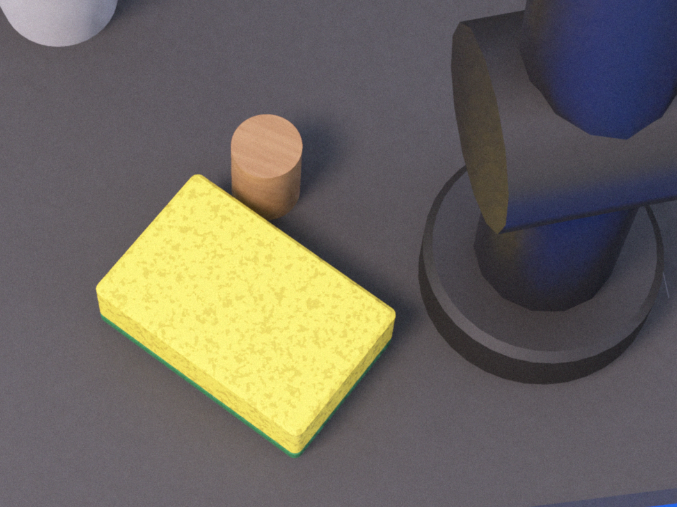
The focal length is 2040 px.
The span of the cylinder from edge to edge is 31 mm.
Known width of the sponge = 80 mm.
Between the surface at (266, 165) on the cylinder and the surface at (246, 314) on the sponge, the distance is 70 mm.
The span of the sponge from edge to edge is 80 mm.
